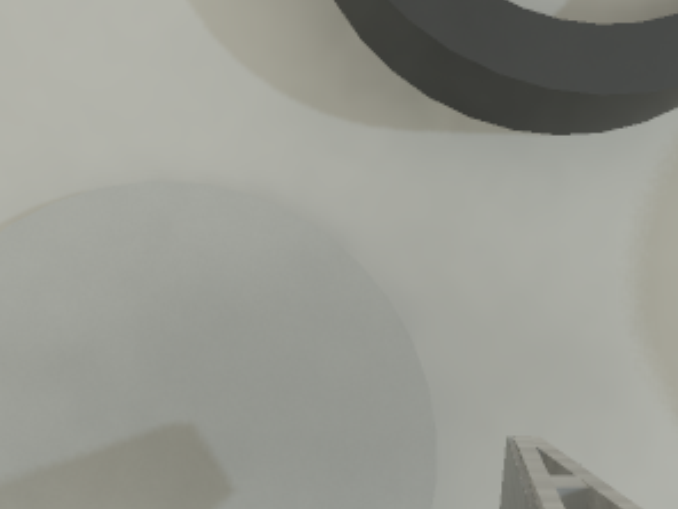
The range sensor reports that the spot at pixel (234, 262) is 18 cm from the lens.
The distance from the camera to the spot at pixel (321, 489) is 17.4 cm.
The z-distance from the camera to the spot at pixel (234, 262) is 18 cm.
